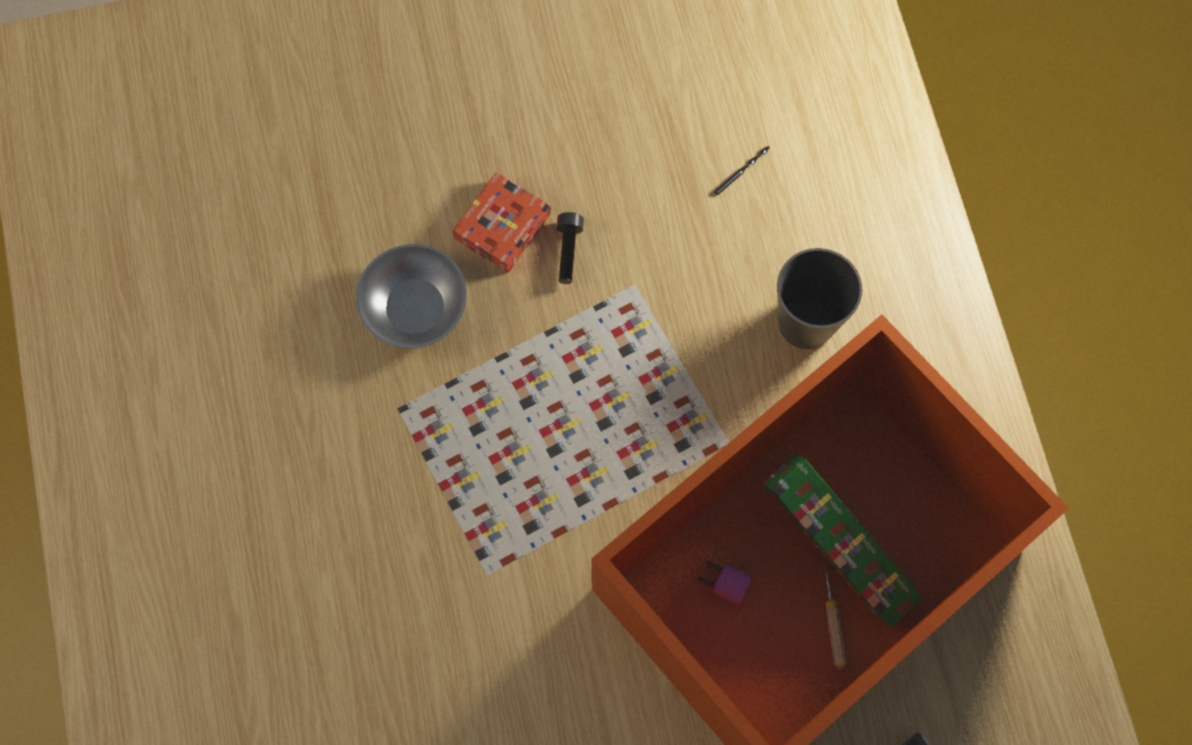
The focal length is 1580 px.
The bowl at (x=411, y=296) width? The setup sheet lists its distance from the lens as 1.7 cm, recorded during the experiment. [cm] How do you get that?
1.7 cm can't be right, so I'll go by the picture.
Distance ≈ 173.4 cm
Endpoints: (356, 296), (466, 296)
Size in the image = 466 - 356 = 110 px
Actual size = distance * size in the image / focal length = 173.4 * 110 / 1580 = 12.1 cm
